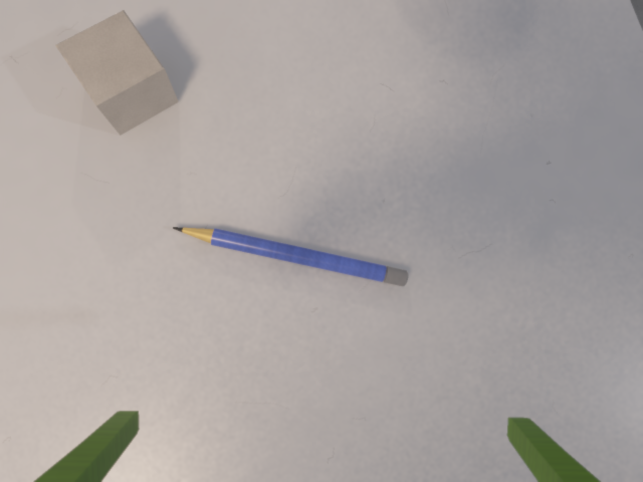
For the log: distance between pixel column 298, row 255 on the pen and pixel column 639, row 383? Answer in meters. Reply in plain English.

Just about 0.208 meters.

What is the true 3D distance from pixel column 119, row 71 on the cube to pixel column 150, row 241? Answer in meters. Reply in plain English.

Just about 0.086 meters.

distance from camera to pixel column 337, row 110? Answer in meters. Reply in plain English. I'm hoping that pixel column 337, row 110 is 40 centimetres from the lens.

0.272 meters, roughly.

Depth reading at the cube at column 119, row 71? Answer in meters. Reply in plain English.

I'd say 0.224 meters.

